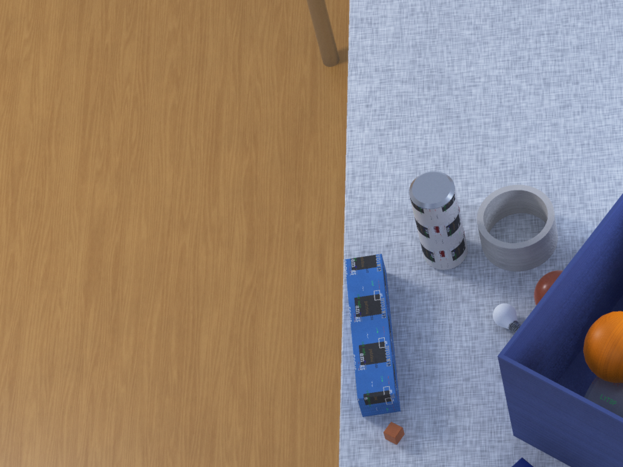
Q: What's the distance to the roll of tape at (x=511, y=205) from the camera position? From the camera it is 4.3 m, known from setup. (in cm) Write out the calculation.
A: Depth = 430.0 cm (from the question)
So the depth is 430.0 cm.
